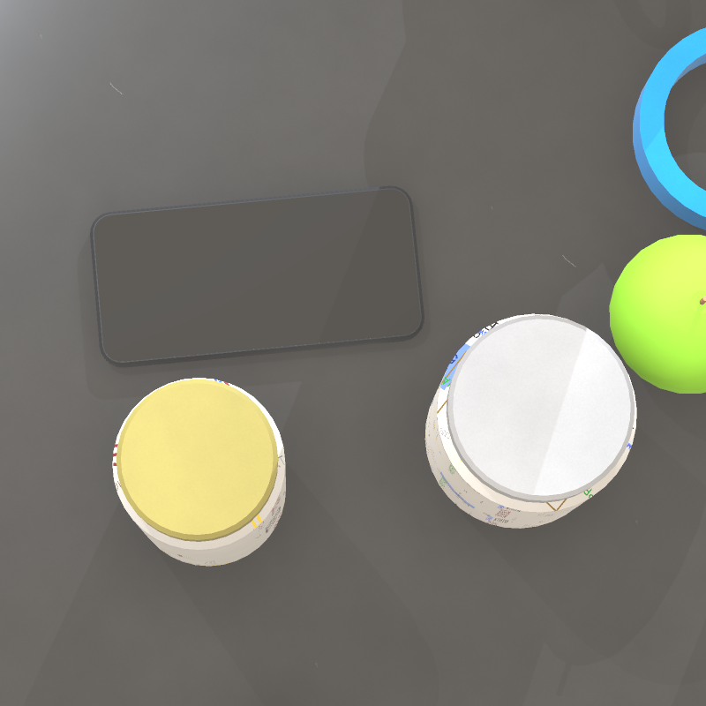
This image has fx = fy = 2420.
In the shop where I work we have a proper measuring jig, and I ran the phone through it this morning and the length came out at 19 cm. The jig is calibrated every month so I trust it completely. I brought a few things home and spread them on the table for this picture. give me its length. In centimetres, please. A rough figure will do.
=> 19 cm
